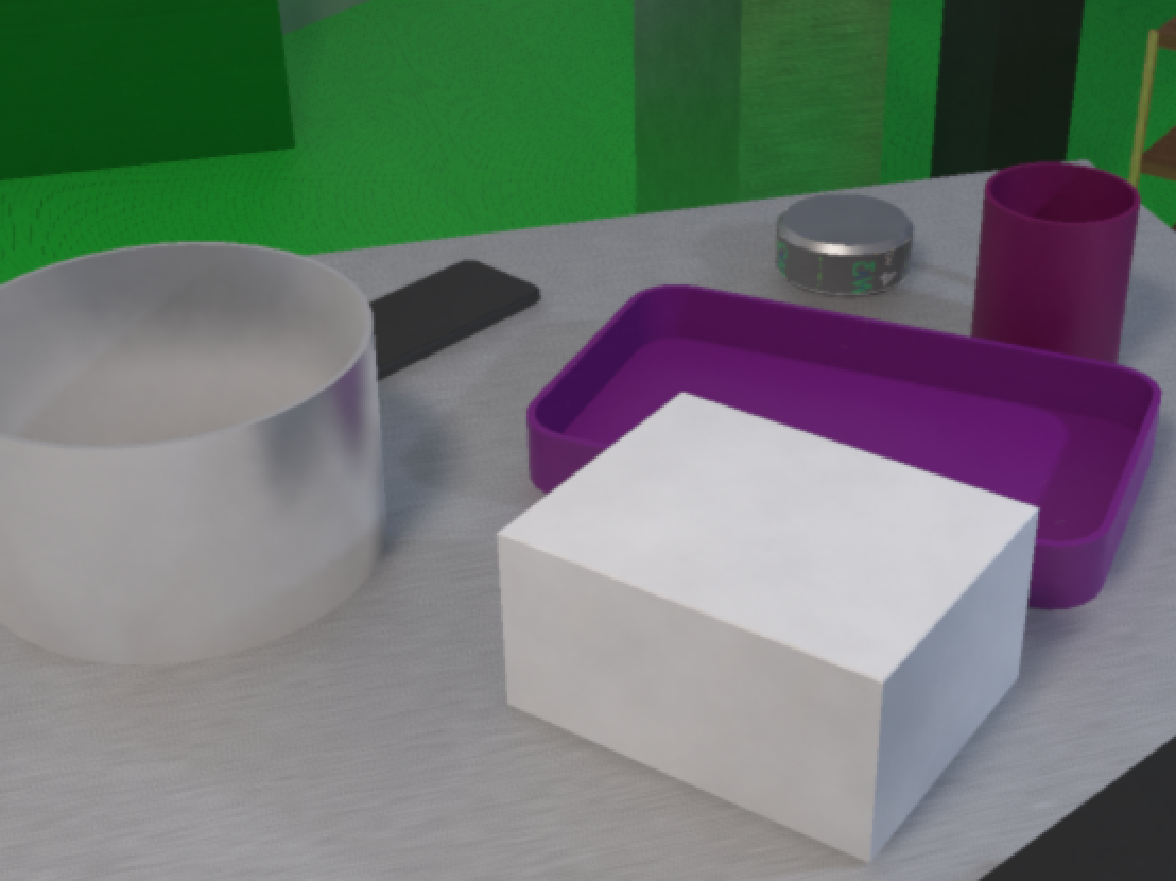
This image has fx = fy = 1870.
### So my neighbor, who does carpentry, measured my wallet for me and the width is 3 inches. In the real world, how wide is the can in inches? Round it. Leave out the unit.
3

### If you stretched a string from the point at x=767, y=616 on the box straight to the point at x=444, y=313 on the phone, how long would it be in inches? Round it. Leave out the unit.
18

